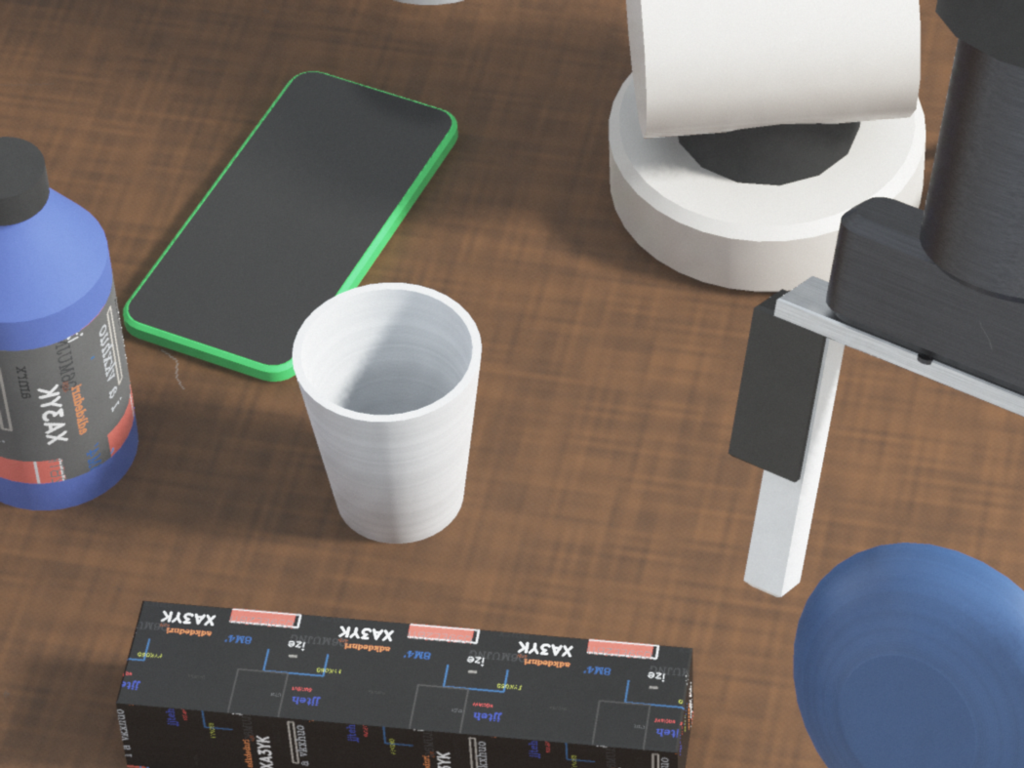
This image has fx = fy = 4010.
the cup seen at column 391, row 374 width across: 0.06 meters
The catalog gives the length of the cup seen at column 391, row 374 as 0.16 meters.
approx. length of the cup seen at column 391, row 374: 0.16 meters
